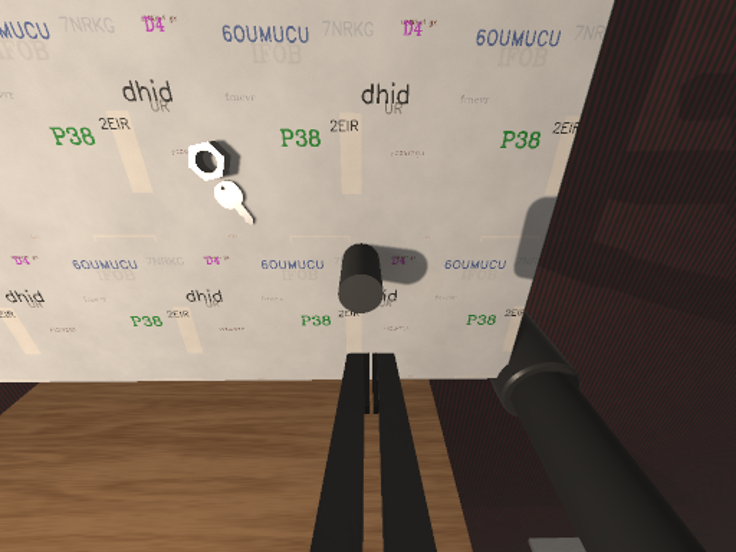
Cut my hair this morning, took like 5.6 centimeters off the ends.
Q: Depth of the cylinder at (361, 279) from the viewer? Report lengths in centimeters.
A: About 23 centimeters.
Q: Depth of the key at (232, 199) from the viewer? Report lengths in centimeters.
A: About 25.9 centimeters.
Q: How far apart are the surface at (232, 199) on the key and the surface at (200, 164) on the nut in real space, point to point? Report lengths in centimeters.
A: About 3.3 centimeters.
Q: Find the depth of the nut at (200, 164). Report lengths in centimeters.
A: About 24.2 centimeters.
